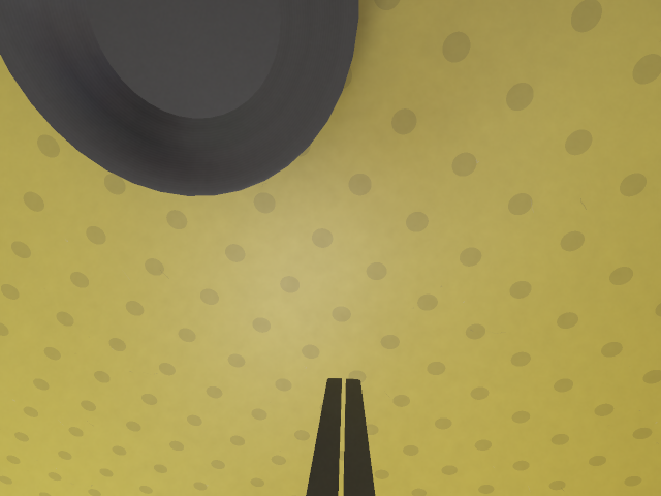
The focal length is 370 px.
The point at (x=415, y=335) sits 229 millimeters from the camera.
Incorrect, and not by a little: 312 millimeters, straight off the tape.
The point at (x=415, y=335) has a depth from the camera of 312 millimeters.
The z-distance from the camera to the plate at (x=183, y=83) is 233 millimeters.
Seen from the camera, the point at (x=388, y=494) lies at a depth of 410 millimeters.
